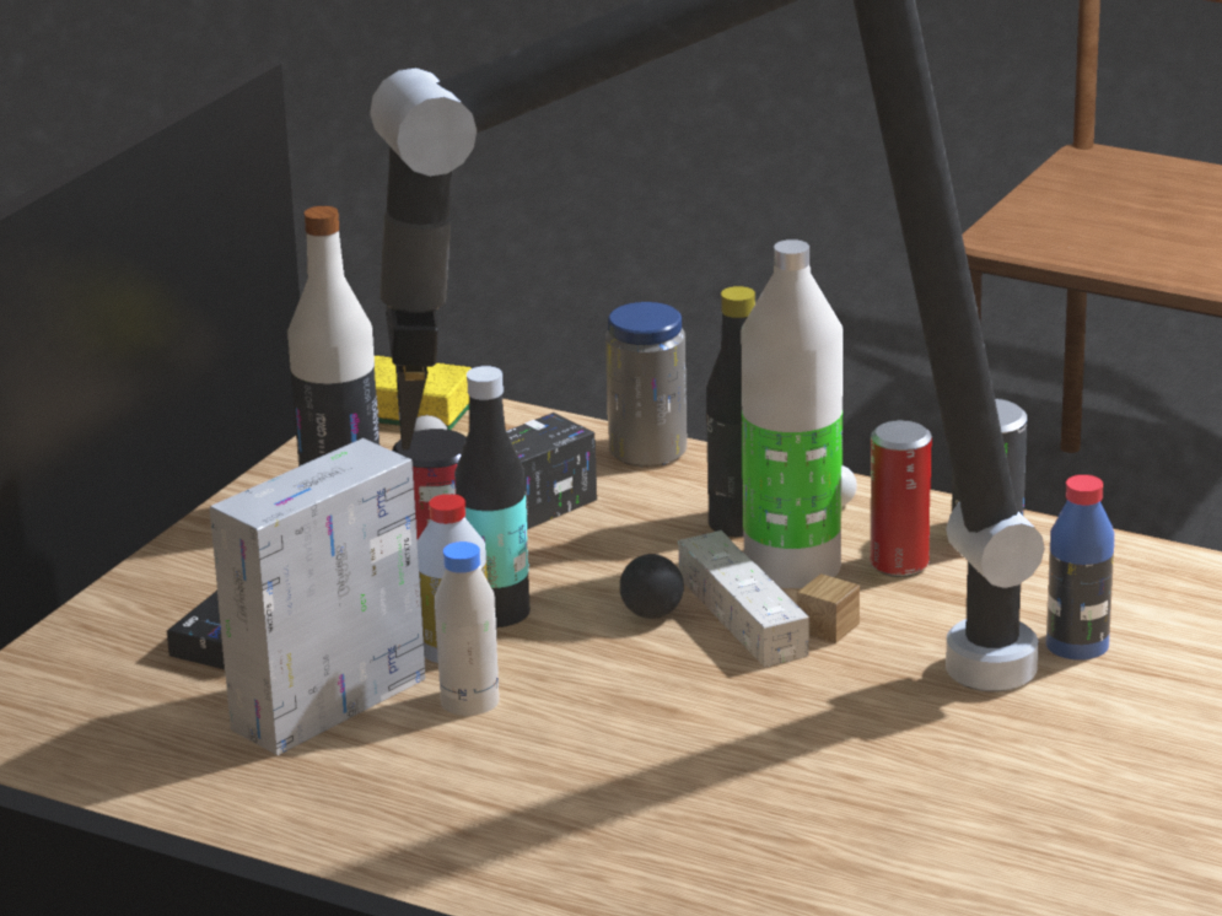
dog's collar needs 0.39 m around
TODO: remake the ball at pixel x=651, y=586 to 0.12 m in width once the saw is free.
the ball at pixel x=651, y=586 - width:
0.06 m.
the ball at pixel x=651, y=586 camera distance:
2.78 m.
